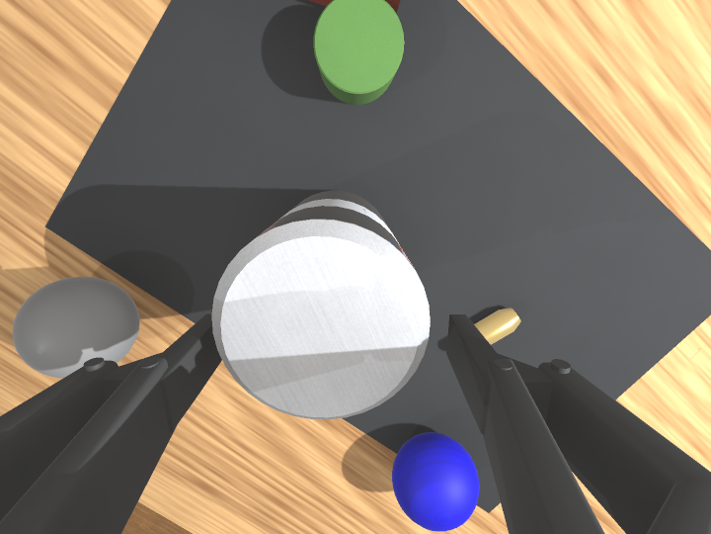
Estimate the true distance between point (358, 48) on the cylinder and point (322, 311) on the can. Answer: Approximately 12.8 cm.
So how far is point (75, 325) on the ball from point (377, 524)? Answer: Approximately 25.9 cm.
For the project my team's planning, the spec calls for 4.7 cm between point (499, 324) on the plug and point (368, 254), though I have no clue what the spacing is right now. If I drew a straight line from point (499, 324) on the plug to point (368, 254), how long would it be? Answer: Approximately 15.6 cm.
